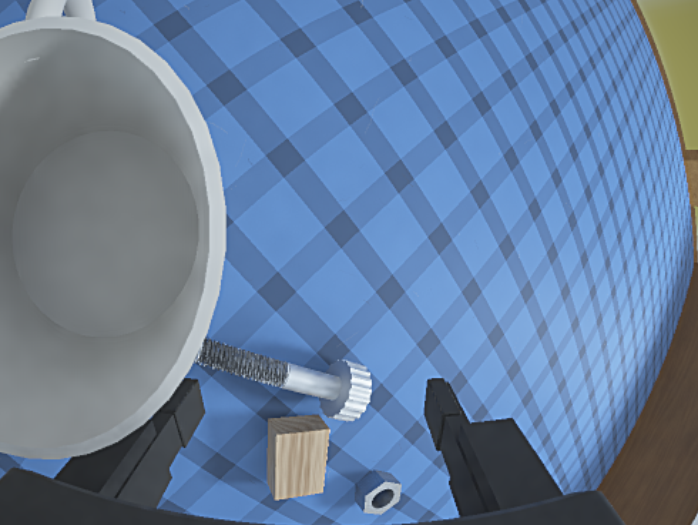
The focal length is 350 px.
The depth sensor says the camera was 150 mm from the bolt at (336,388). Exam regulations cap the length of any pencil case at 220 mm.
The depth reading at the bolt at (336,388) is 150 mm.
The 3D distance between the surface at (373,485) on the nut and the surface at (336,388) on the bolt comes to 81 mm.
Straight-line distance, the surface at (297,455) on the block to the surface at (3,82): 180 mm.
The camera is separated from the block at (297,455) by 148 mm.
